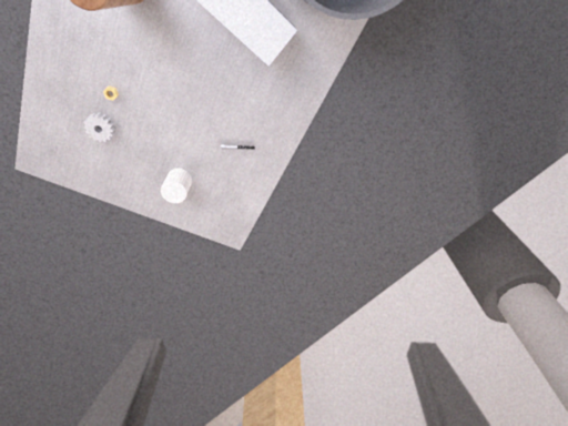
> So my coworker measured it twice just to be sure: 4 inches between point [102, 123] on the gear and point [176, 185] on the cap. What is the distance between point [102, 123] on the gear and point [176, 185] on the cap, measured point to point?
4 inches
